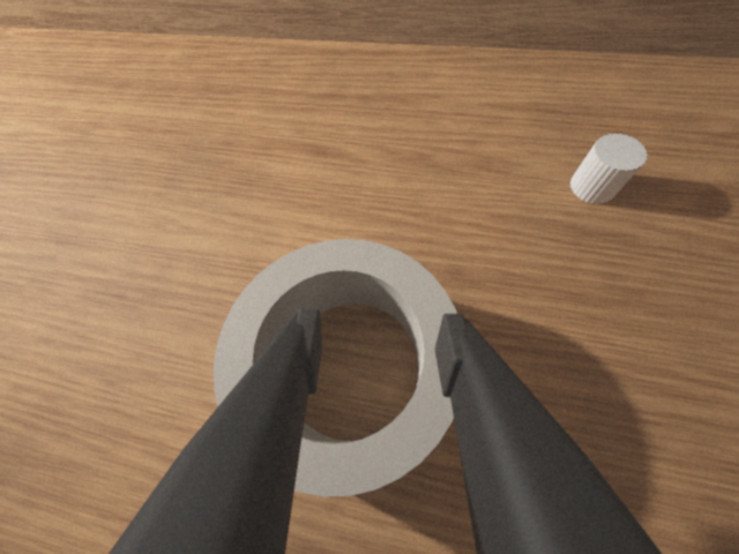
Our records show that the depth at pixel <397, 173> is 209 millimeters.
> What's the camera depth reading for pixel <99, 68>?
Depth: 281 millimeters.
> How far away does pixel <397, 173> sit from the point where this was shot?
That's given as 209 millimeters.
